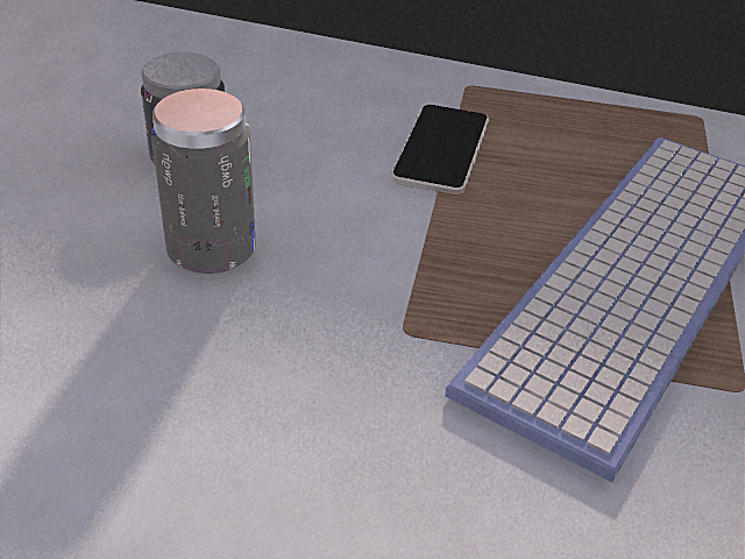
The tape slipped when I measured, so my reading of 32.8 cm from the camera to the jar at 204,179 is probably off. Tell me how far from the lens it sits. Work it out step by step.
Physical span ≈ 14.9 cm
Edge pixels: (197, 88), (209, 273)
Apparent span = sqrt((209 - 197)^2 + (273 - 88)^2) = 185 px
Focal length ≈ 890 px
Distance = focal length * physical span / apparent span = 890 * 14.9 / 185 = 71.7 cm
